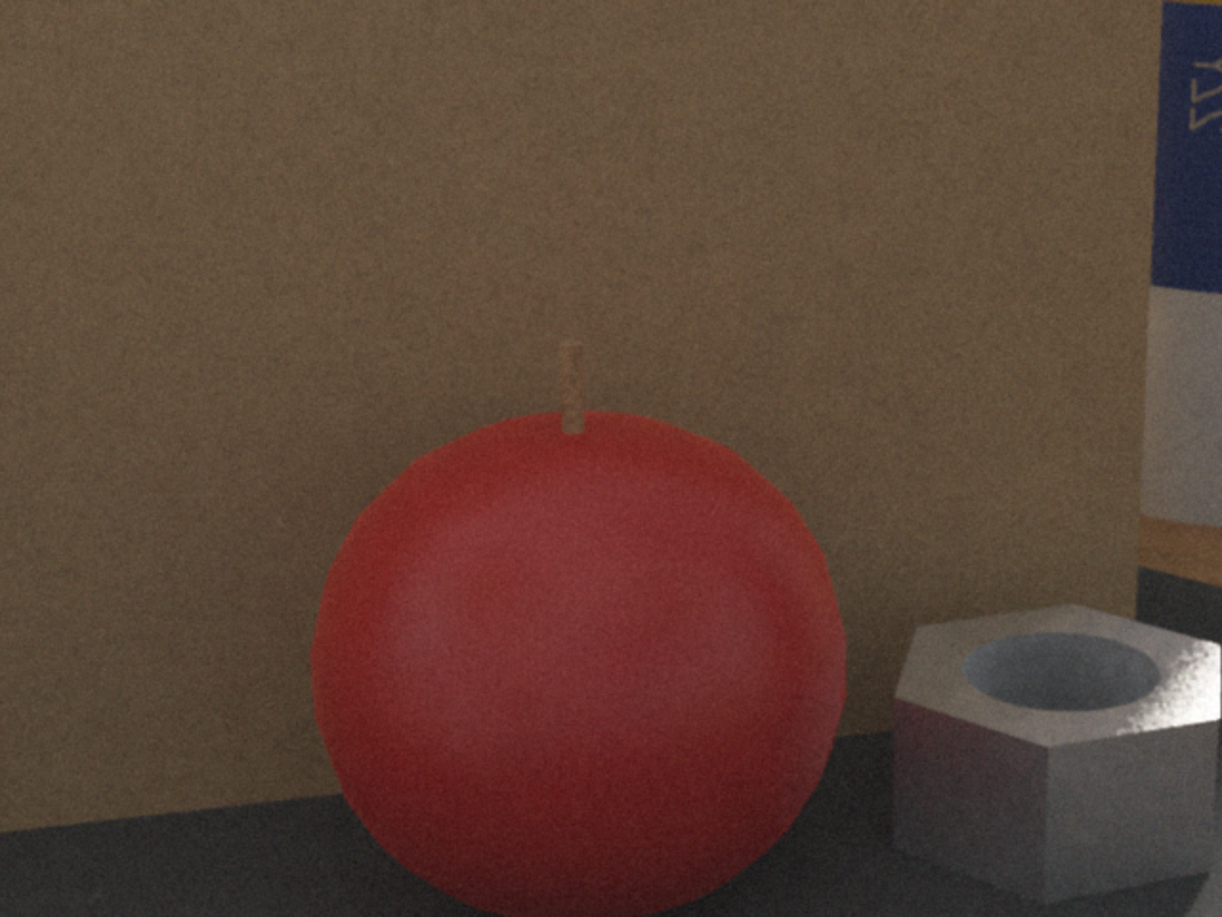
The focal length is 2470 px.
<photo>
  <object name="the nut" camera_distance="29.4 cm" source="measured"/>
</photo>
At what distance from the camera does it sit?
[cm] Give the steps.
Depth ~ 29.4 cm (from the question)
There's nothing to calculate: the depth is 29.4 cm.
